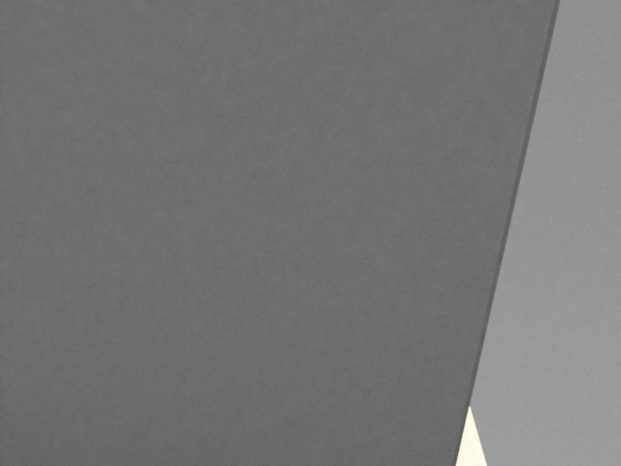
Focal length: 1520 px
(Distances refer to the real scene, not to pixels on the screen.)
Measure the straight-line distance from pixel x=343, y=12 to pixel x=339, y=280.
11.5 cm
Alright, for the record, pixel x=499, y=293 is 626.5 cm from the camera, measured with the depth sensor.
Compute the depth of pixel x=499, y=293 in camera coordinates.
626.5 cm
